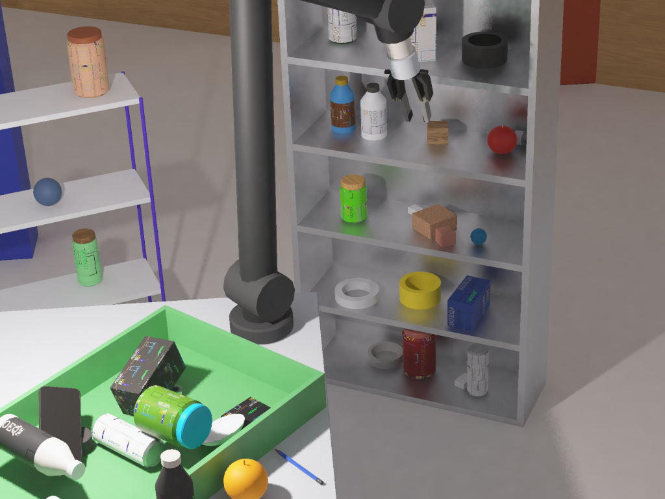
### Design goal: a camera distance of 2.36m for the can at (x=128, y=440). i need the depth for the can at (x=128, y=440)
2.44m.

